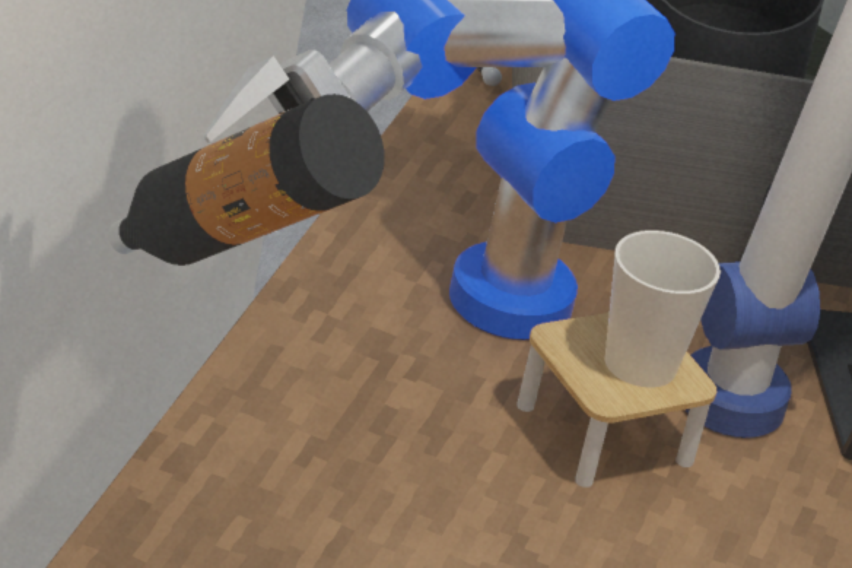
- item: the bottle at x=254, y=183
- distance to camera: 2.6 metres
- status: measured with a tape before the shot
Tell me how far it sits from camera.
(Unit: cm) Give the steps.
Distance ≈ 260.0 cm (as stated)
There's nothing to calculate: the depth is 260.0 cm.
